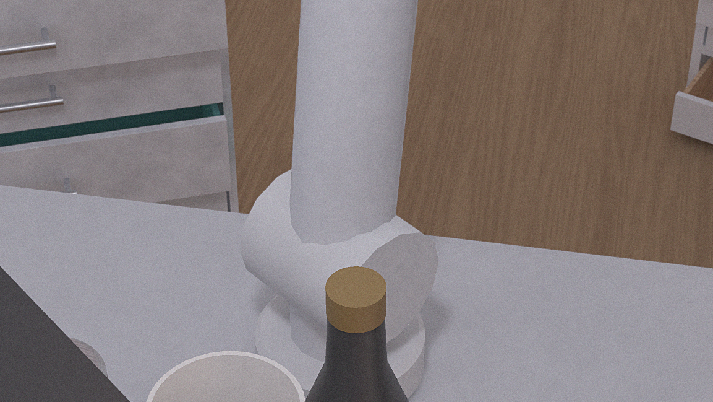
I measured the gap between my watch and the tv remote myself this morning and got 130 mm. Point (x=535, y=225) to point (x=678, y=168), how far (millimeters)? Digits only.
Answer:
280
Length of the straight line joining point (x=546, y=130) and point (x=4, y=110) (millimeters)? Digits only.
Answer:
1038
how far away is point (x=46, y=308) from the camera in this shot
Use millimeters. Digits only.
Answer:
1114
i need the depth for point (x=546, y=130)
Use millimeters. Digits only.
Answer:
2653
